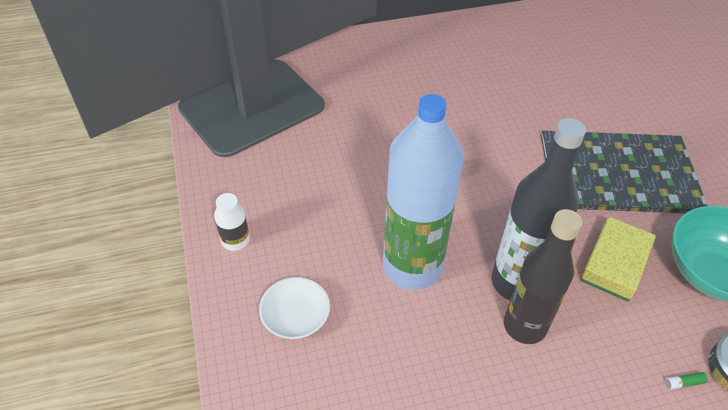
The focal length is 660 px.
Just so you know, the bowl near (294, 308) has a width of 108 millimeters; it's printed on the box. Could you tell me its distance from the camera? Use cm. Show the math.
Actual size = 10.8 cm (from the question)
Endpoints: (259, 308), (329, 308)
Size in pixels = 329 - 259 = 70 px
Depth = focal length * actual size / size in pixels = 660 * 10.8 / 70 = 101.8 cm
